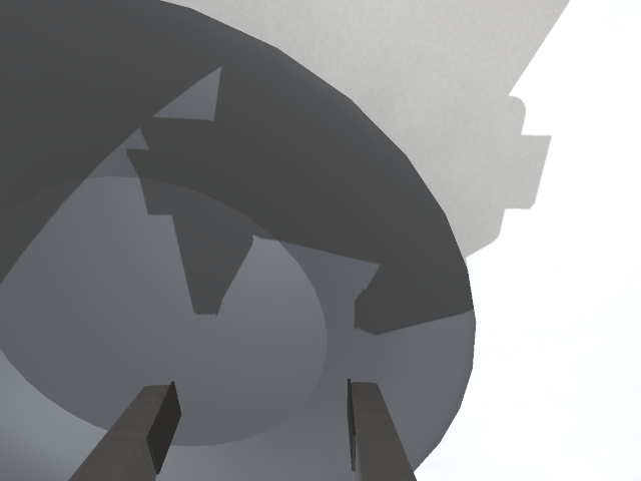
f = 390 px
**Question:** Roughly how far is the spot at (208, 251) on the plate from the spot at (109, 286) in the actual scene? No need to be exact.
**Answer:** 4 centimetres

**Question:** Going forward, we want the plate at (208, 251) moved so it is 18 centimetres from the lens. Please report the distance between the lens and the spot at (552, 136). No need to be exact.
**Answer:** 10 centimetres

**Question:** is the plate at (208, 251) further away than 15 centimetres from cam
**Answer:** no

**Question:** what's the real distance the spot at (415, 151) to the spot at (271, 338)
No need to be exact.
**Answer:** 7 centimetres

